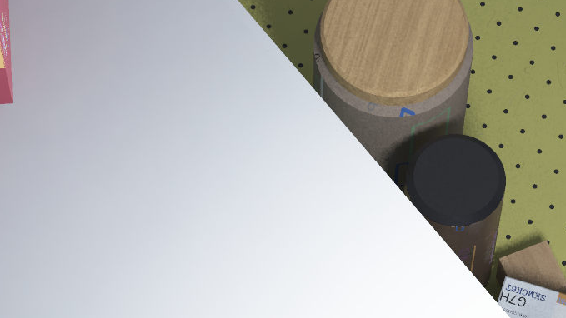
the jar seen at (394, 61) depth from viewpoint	1574 millimeters.
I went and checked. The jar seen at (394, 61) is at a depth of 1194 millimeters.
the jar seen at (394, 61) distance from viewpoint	1194 millimeters.
